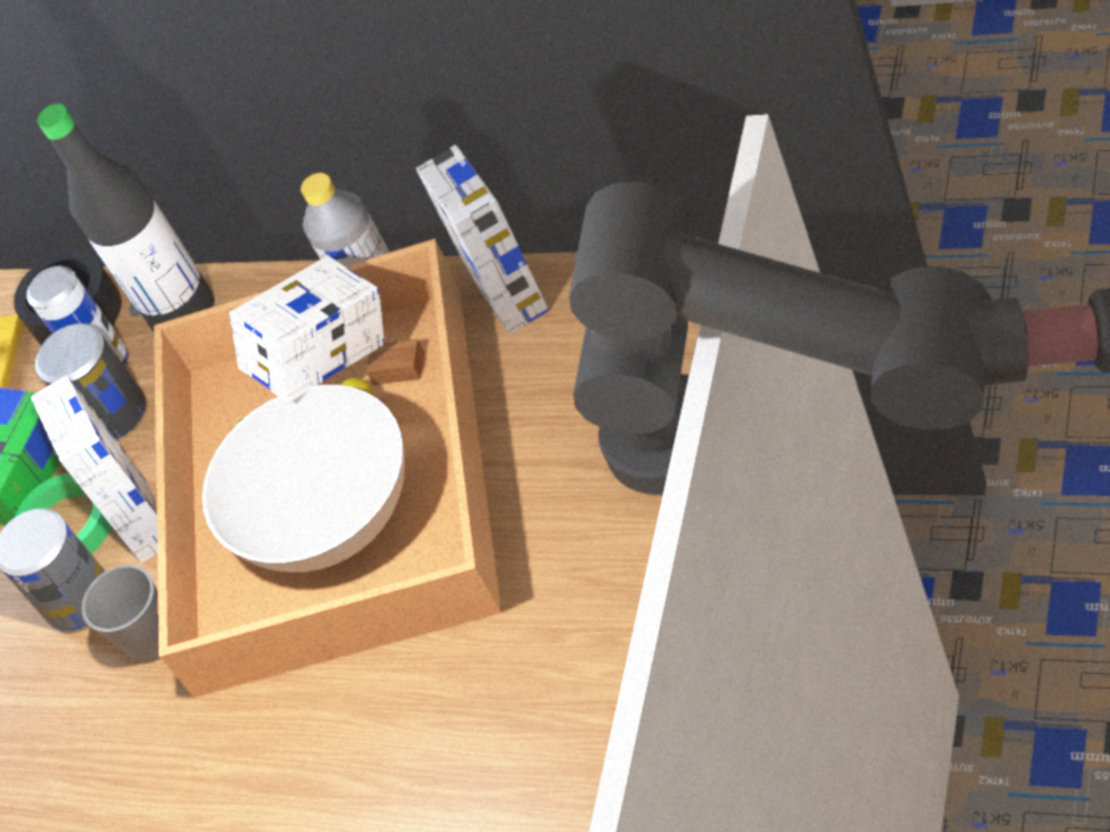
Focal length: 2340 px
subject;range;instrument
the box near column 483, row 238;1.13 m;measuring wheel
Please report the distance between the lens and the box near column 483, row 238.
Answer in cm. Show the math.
Distance from the camera ≈ 113.0 cm (given)
So the depth is 113.0 cm.
